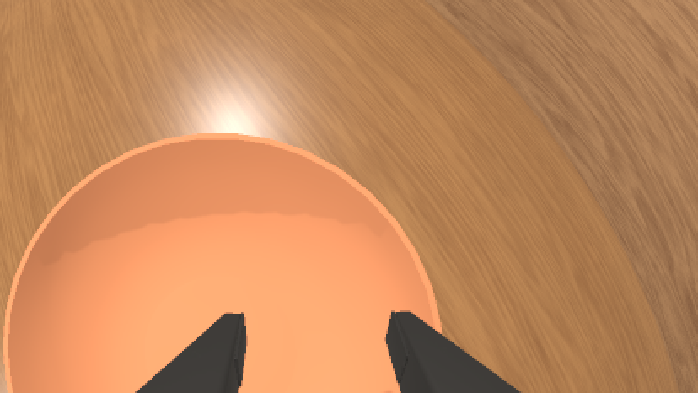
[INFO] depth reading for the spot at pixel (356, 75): 0.245 m.
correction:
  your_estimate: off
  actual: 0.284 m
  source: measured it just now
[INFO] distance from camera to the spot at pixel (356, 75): 0.284 m.
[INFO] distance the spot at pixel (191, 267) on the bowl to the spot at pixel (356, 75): 0.195 m.
